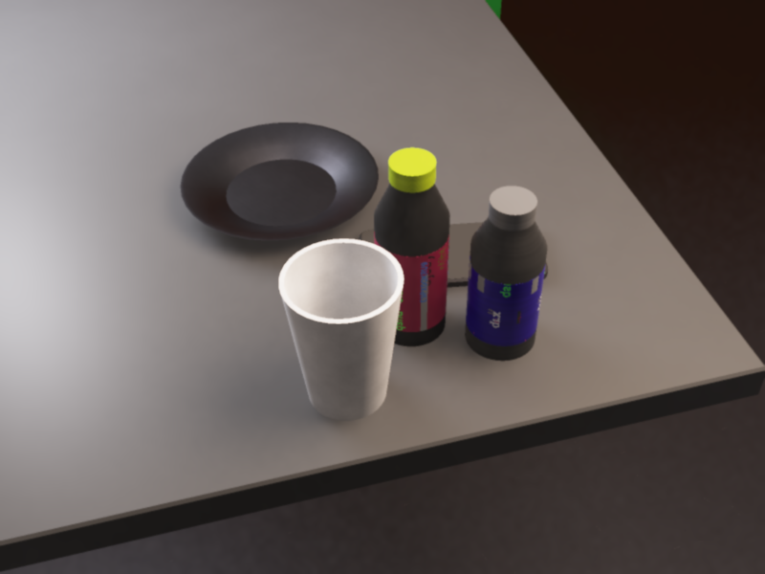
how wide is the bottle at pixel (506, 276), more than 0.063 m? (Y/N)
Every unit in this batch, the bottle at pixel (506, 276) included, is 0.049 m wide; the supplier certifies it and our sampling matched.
N
